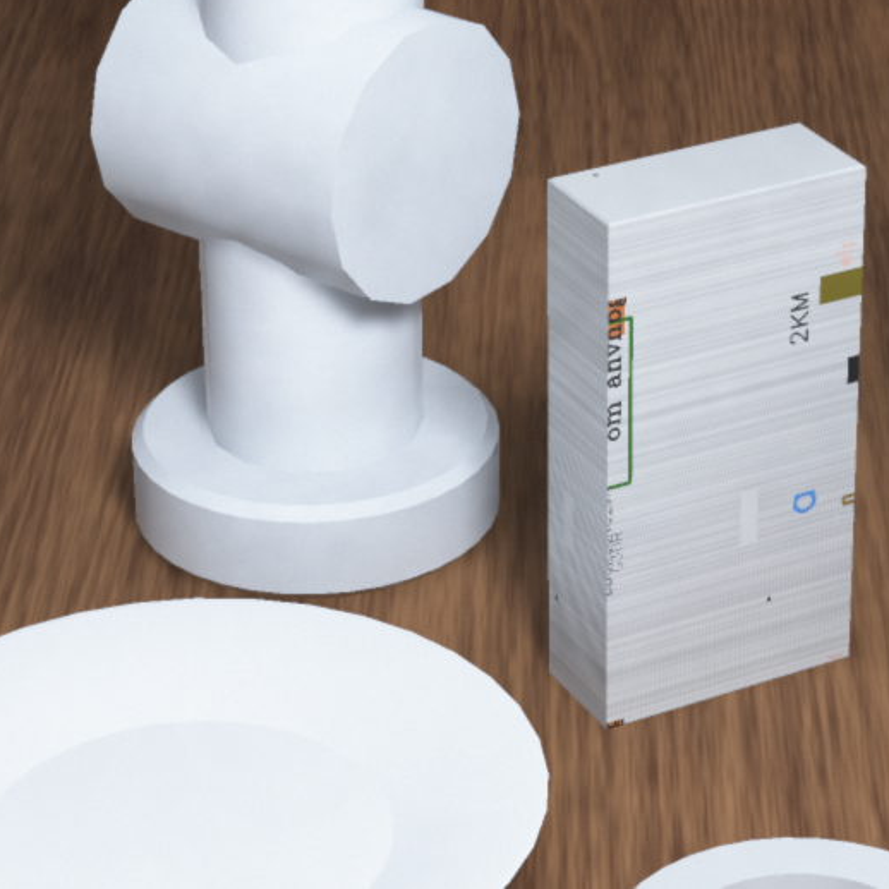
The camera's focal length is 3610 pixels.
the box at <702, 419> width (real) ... 9.7 cm
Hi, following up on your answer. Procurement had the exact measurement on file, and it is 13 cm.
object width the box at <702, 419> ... 13 cm
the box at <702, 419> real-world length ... 24 cm
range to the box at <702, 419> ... 147.1 cm
